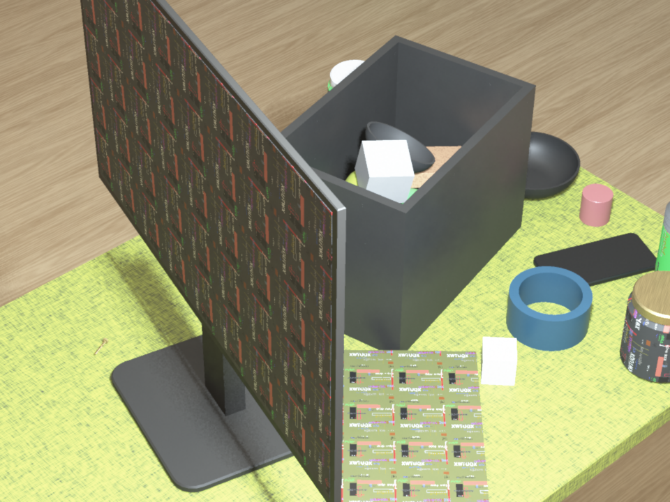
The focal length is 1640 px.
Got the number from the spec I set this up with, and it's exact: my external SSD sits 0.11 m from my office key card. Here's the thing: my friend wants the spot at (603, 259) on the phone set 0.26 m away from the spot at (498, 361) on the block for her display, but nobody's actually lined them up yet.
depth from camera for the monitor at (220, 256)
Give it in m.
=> 1.65
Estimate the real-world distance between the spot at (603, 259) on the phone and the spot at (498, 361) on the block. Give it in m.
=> 0.27
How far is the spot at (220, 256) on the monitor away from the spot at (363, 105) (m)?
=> 0.46
